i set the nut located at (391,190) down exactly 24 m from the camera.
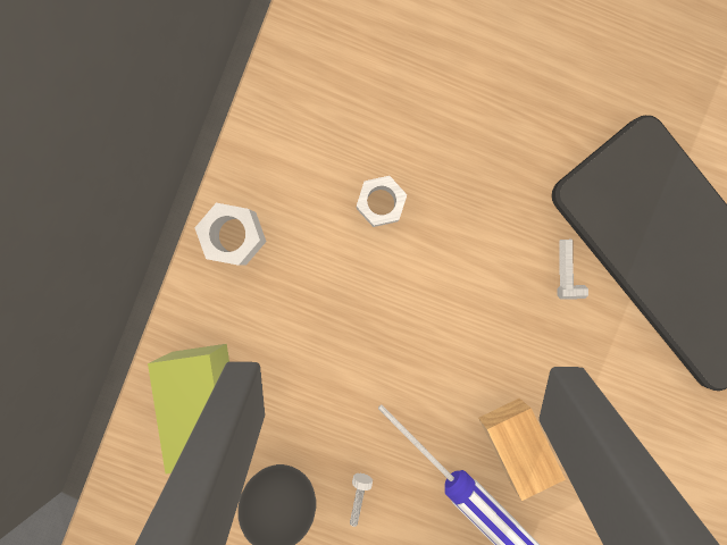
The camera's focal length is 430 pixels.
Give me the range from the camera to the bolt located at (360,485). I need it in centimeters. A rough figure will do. It's roughly 25 cm from the lens.
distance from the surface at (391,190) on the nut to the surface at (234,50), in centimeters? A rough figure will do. They're about 82 cm apart.
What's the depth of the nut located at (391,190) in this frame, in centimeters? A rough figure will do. Roughly 24 cm. The 24 m figure must have the wrong number or unit.
